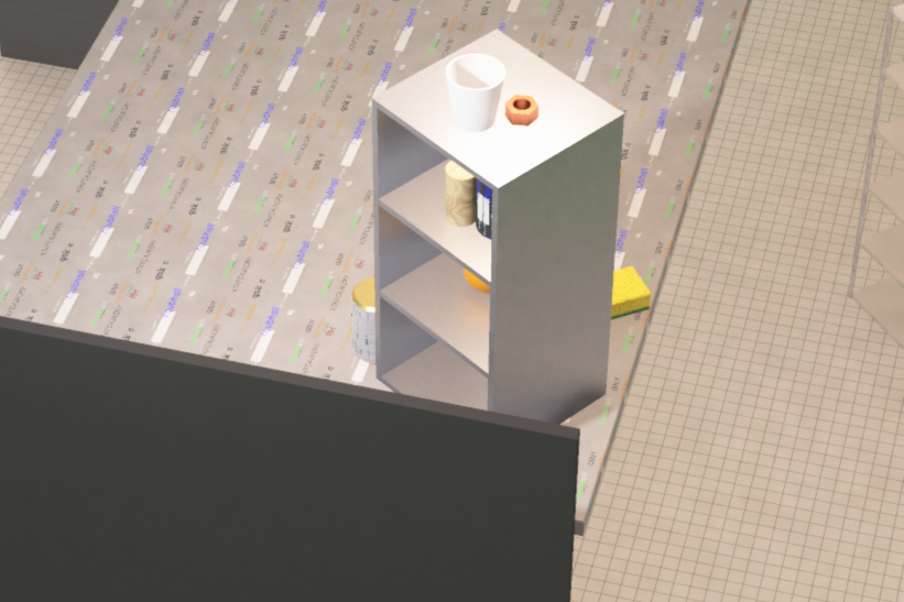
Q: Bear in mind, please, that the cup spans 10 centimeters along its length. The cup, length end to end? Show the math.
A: Physical size ≈ 10.0 cm, as given
No estimate is needed, so the answer is 10.0 cm.
